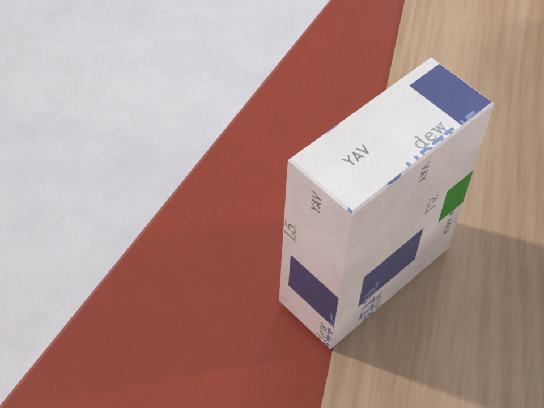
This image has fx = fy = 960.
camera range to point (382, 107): 297mm
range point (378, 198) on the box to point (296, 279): 61mm
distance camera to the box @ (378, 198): 280mm
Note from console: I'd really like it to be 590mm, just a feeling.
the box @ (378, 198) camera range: 280mm
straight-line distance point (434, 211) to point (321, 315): 53mm
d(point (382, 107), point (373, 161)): 22mm
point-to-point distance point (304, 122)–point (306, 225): 114mm
